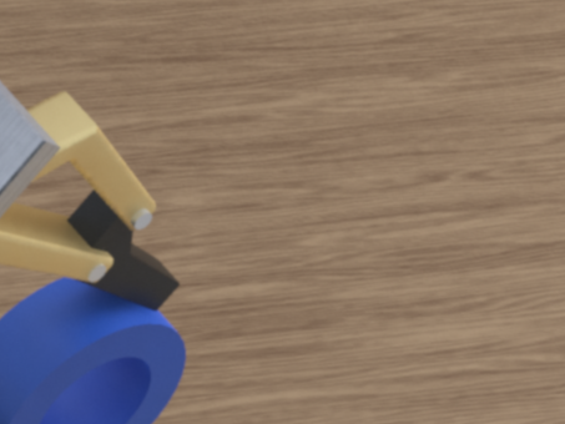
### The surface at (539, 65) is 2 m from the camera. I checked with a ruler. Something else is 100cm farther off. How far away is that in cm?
That would be 300cm.

